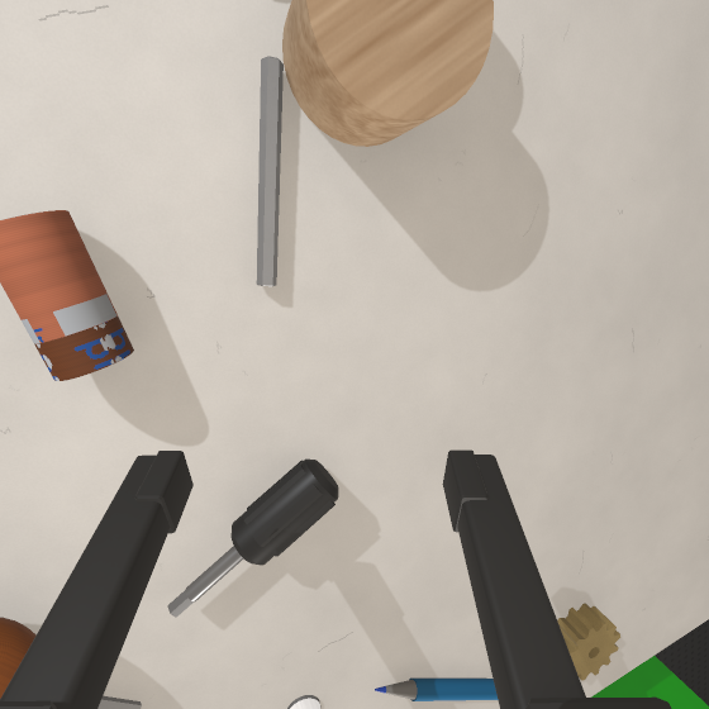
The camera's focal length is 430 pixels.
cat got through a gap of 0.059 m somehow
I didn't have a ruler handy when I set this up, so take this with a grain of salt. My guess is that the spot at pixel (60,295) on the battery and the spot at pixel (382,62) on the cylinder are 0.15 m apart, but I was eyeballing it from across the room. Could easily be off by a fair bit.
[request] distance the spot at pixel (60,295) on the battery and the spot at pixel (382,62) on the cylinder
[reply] Approximately 0.121 m.
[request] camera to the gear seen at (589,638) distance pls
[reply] Approximately 0.276 m.
